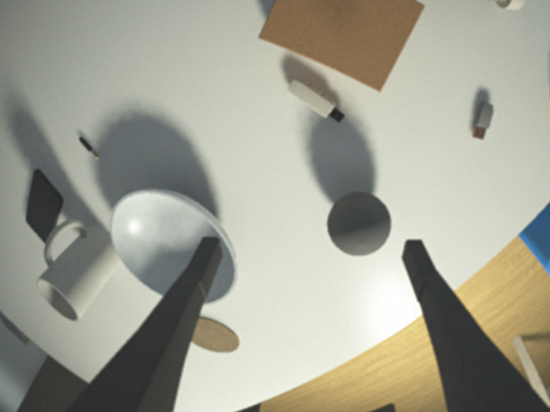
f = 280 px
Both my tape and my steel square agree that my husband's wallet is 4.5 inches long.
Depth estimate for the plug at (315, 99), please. About 8.1 inches.
